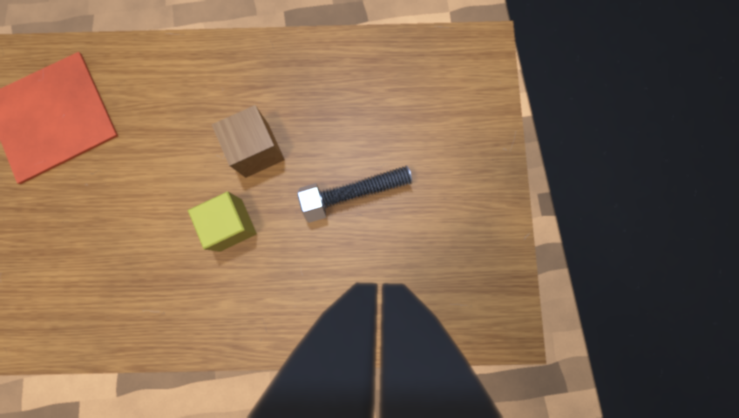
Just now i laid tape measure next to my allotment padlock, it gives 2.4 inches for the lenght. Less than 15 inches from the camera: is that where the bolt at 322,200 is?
yep
